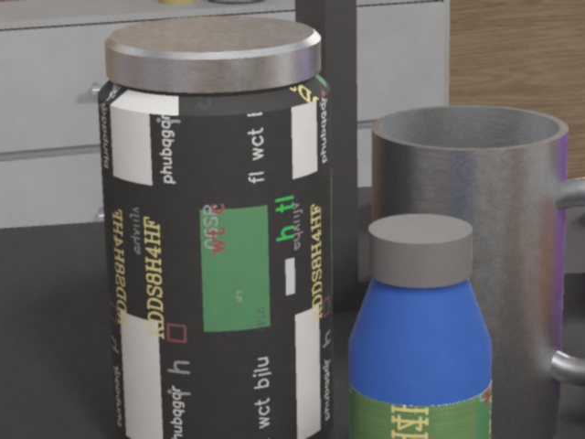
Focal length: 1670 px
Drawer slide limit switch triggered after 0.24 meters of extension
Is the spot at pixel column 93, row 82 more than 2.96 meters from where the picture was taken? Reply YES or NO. NO
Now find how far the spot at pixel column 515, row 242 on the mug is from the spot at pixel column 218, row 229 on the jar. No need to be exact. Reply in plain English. Around 0.11 meters.
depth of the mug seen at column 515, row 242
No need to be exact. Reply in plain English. 0.58 meters, roughly.
